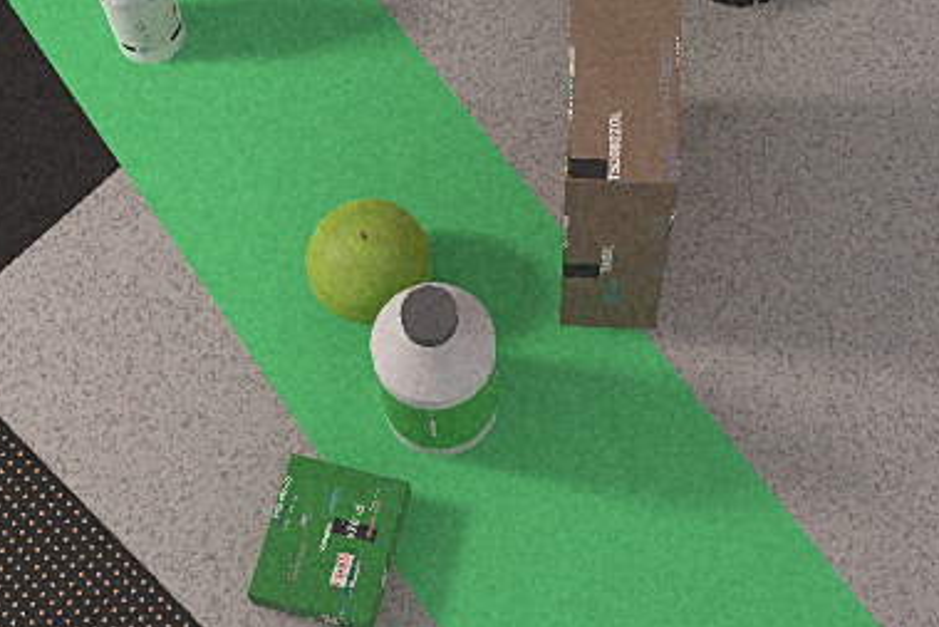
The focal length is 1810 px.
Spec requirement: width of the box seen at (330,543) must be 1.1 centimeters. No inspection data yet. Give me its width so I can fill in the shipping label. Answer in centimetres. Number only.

7.3

